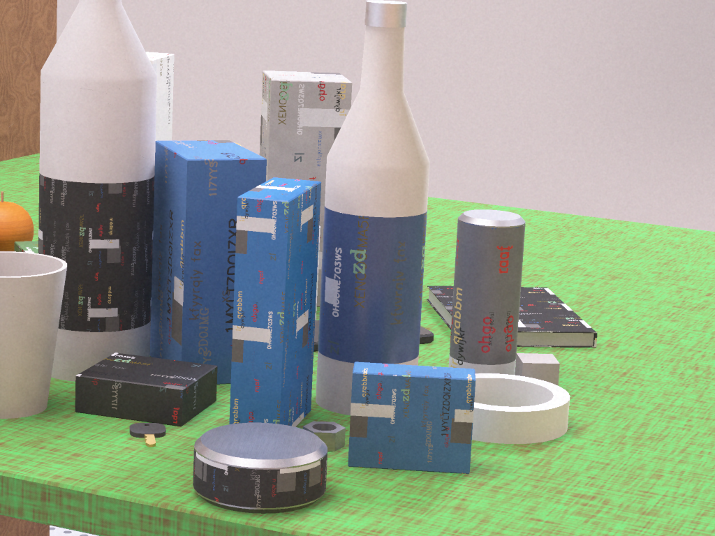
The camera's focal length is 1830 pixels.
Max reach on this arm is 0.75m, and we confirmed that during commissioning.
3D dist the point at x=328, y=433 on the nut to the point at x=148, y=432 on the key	0.13m
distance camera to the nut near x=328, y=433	1.26m
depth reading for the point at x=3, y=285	1.27m
